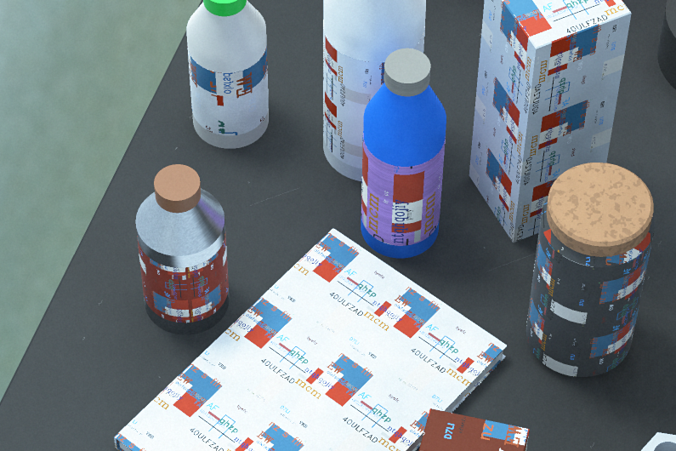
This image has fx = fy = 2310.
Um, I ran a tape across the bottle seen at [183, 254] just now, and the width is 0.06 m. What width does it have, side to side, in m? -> Based on your figure, 0.06 m.
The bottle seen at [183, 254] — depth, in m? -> That's 1.56 m.
